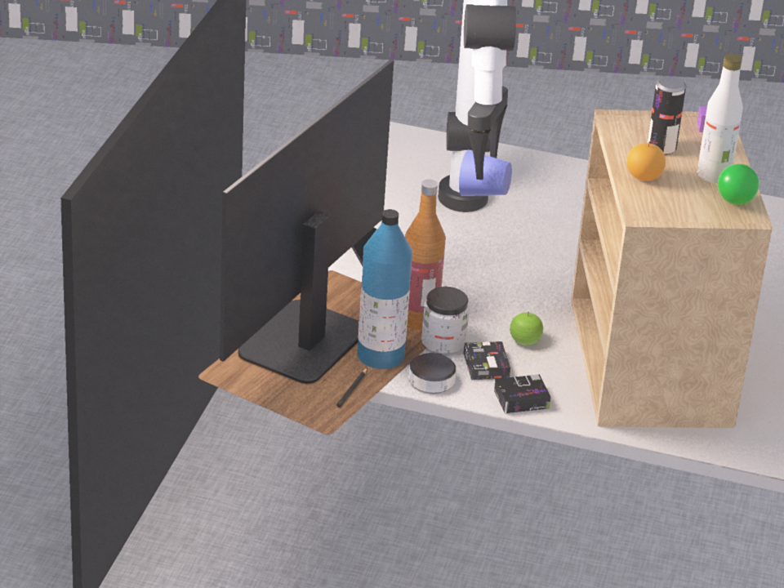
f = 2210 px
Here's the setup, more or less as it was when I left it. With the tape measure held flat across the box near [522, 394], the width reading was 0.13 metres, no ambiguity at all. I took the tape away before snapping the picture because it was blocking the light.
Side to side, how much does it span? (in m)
0.13 metres.
